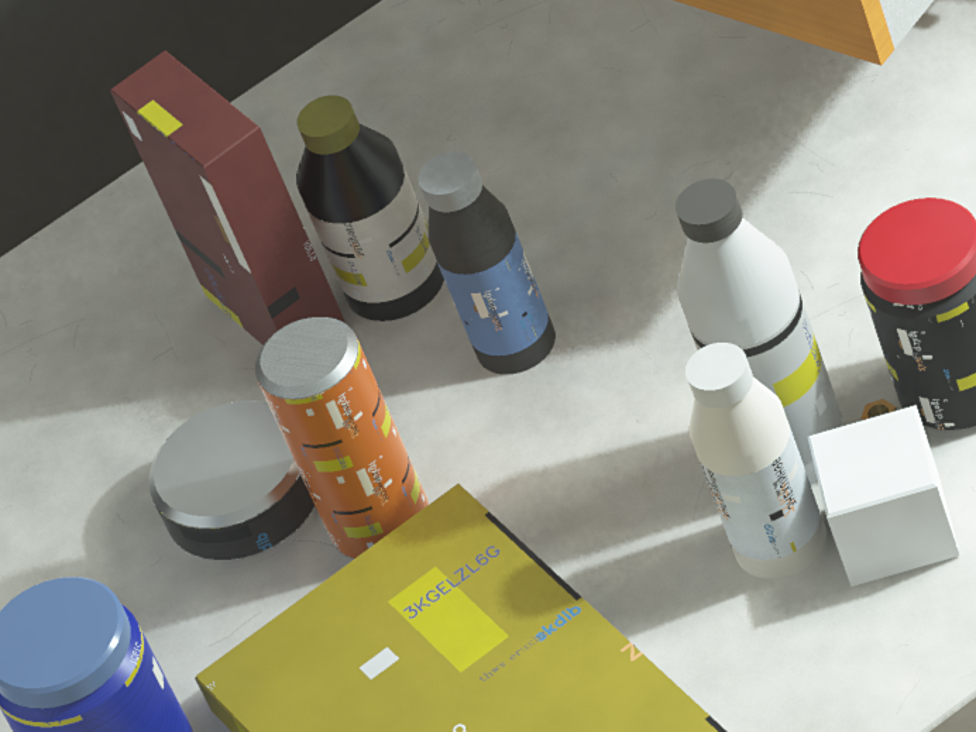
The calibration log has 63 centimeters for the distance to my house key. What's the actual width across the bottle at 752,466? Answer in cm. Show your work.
Distance ~ 239.3 cm
Edge pixels: (706, 476), (794, 444)
Apparent size = sqrt((794 - 706)**2 + (476 - 444)**2) = 94 px
Focal length ~ 4980 px
True size = distance * apparent size / focal length = 239.3 * 94 / 4980 = 4.5 cm
